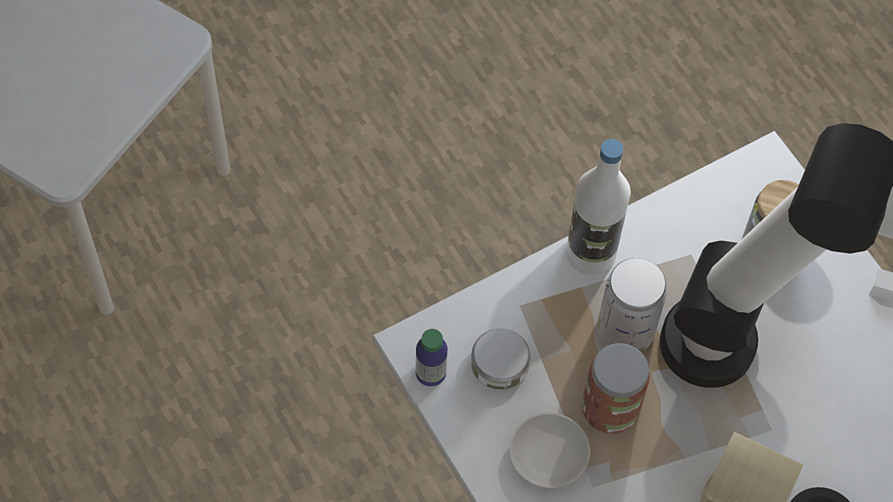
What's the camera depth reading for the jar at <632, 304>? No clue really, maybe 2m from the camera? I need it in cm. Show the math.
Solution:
Actual size ≈ 8.4 cm
Endpoints: (602, 297), (661, 310)
Size in the image = √((661 - 602)² + (310 - 297)²) = 60 px
Focal length ≈ 1790 px
Distance = focal length · actual size / size in the image = 1790 · 8.4 / 60 = 250.6 cm
